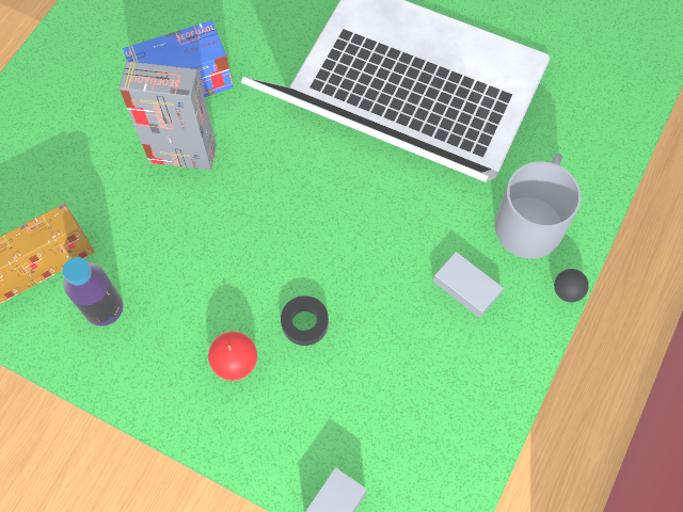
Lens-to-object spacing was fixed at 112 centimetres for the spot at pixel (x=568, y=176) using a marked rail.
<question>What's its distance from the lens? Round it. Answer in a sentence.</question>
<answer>The camera is 112 centimetres from the spot at pixel (x=568, y=176).</answer>
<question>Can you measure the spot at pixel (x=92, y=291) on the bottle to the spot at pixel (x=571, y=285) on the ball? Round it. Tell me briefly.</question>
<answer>Straight line: 58 centimetres.</answer>
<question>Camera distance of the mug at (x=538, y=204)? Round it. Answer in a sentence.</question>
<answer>It's 120 centimetres away.</answer>
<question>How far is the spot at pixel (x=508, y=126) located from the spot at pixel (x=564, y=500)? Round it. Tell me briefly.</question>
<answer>Straight line: 87 centimetres.</answer>
